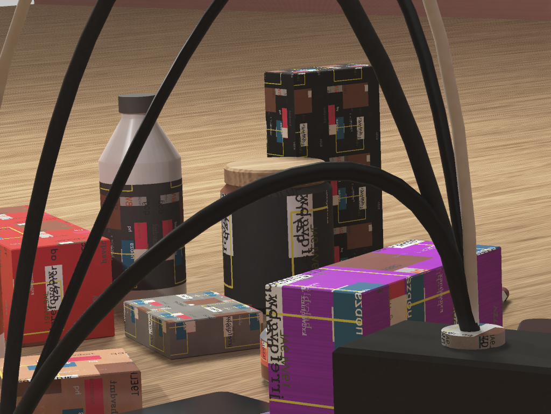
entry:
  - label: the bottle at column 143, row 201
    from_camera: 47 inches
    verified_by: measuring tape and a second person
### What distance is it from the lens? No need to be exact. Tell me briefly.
Depth: 47 inches.

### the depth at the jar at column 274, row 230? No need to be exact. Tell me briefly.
The camera is 46 inches from the jar at column 274, row 230.

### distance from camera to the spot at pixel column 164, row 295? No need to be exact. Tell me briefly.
Depth: 47 inches.

